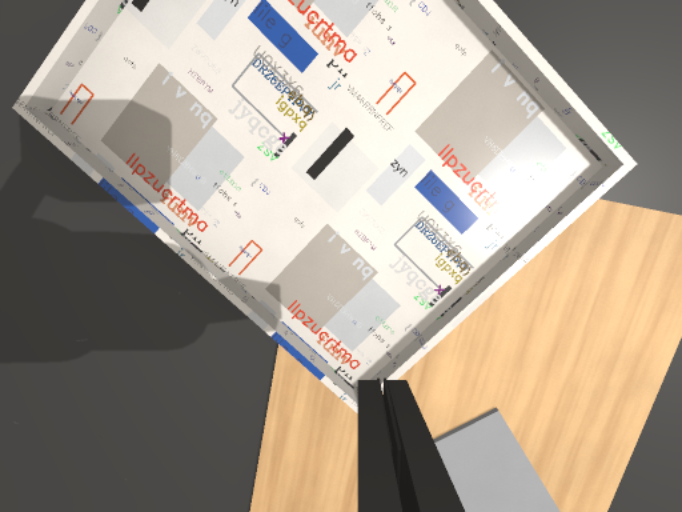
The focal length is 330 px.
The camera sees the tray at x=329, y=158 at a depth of 0.169 metres.
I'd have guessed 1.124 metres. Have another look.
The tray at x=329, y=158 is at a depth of 0.169 metres.
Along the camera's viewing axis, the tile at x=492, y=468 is 0.199 metres out.
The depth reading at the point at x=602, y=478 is 0.201 metres.
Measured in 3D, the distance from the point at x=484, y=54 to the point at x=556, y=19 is 0.039 metres.
